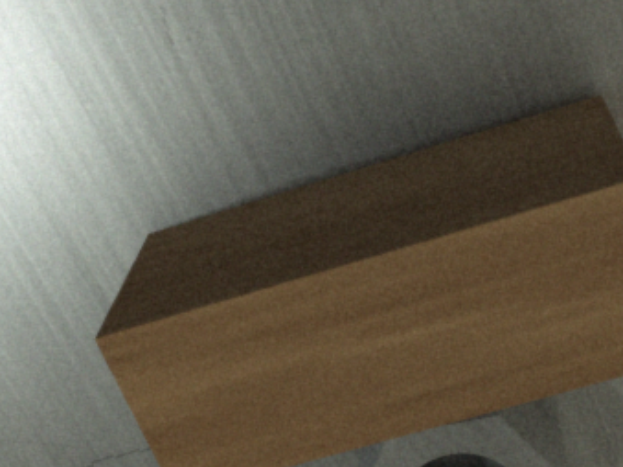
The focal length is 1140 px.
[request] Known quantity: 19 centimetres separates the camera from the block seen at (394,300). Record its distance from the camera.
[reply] 19 centimetres
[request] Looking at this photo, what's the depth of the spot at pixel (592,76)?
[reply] 21.6 centimetres
